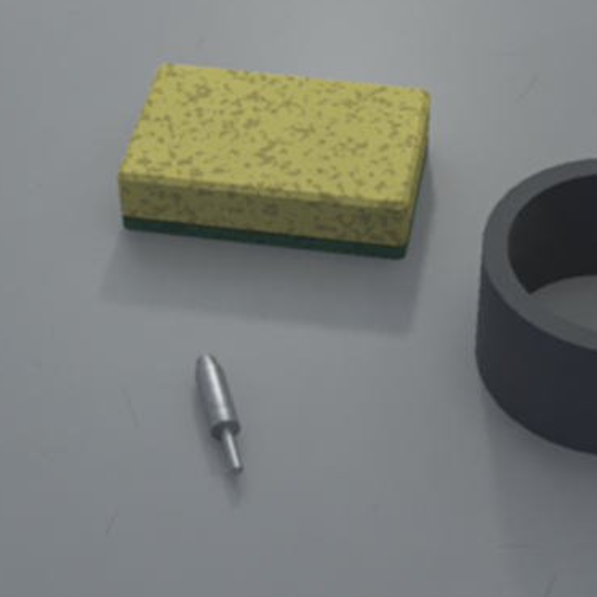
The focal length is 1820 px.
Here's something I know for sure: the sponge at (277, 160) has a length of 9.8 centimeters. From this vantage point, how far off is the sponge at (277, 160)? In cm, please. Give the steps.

True size = 9.8 cm, as given
Endpoints: (128, 143), (421, 175)
Size in pixels = √((421 − 128)² + (175 − 143)²) = 295 px
Depth = focal length × true size / size in pixels = 1820 × 9.8 / 295 = 60.5 cm
